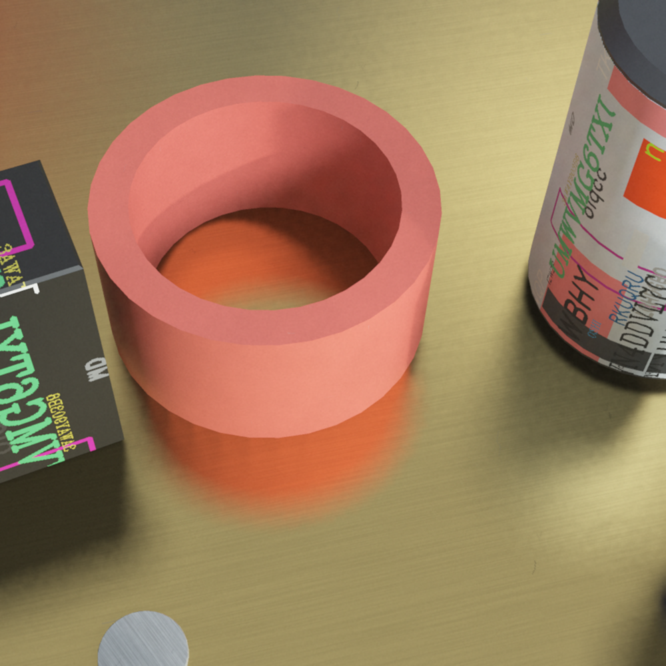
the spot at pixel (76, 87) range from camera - 0.41 m
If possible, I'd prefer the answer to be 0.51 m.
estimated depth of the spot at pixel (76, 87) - 0.41 m
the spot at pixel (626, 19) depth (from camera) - 0.28 m
